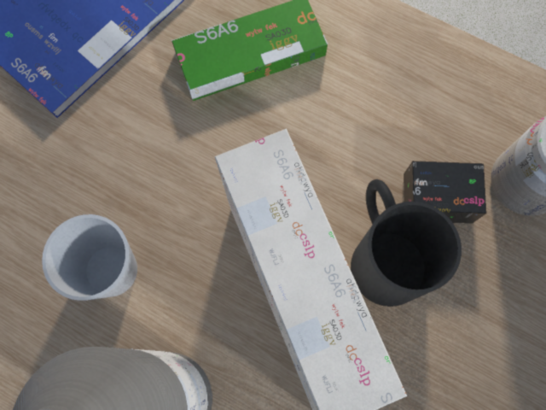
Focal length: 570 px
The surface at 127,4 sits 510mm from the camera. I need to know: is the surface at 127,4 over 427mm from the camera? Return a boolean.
true
